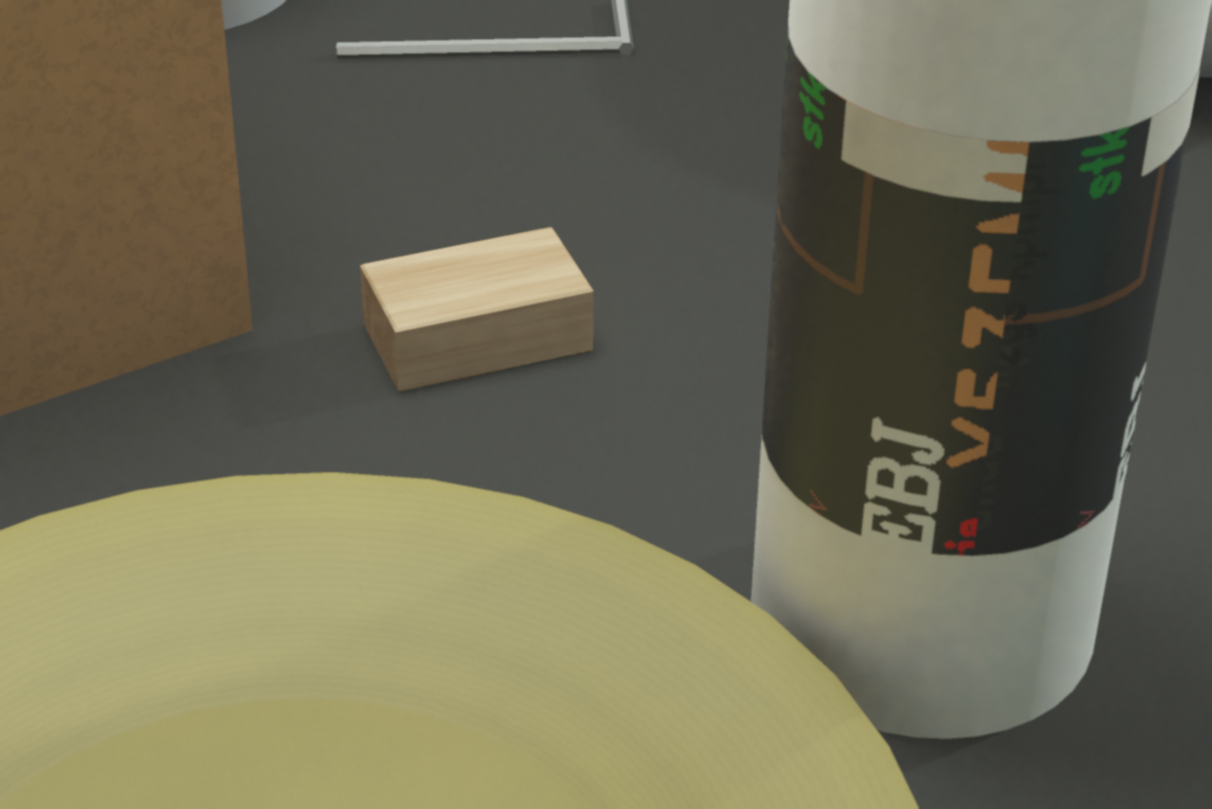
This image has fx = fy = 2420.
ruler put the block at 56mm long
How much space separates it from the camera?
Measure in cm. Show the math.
True size ≈ 5.6 cm (given)
Endpoints: (368, 330), (590, 286)
Size in the image = √((590 - 368)² + (330 - 286)²) = 226 px
Depth = focal length × true size / size in the image = 2420 × 5.6 / 226 = 60.0 cm
